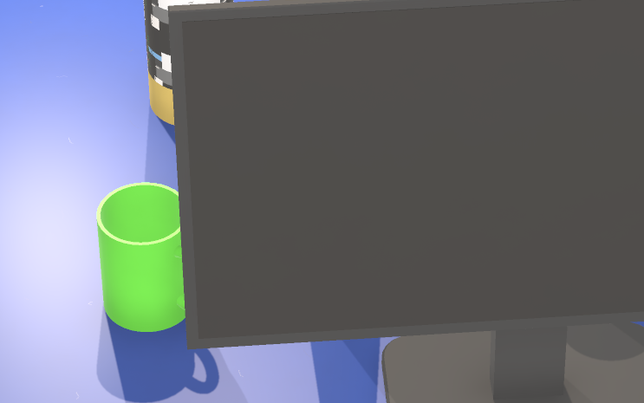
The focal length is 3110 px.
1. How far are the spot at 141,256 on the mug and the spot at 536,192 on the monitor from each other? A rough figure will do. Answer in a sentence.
Taking depth into account, the spot at 141,256 on the mug and the spot at 536,192 on the monitor are 0.3 meters apart.
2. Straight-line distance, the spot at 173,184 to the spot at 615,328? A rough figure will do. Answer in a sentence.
The straight-line distance between the spot at 173,184 and the spot at 615,328 is 0.4 meters.
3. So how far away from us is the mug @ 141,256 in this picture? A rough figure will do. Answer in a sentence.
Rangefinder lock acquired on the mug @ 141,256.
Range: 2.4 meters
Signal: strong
The z-distance from the camera to the mug @ 141,256 is 2.4 meters.
